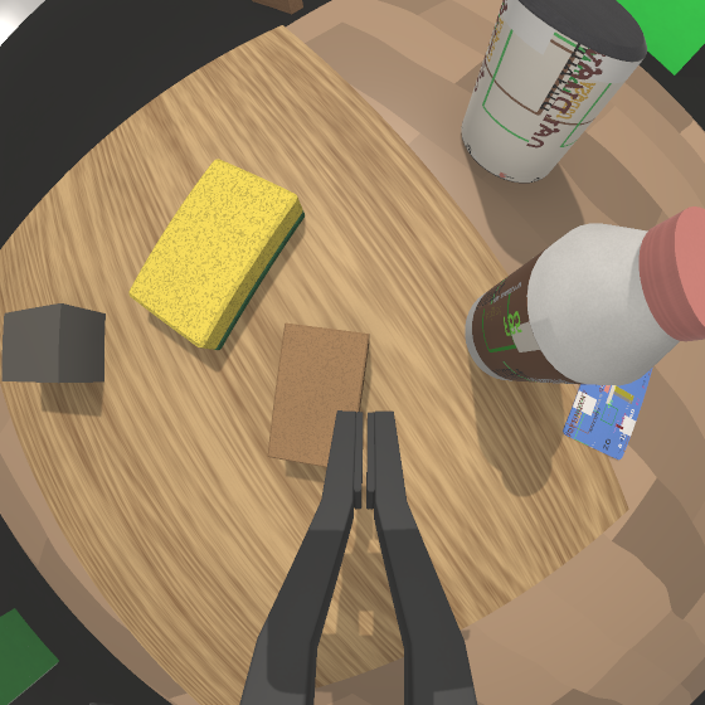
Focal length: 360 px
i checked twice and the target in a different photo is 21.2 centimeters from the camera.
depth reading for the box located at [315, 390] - 16 centimeters
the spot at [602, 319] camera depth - 7.8 centimeters
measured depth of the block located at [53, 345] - 16.1 centimeters
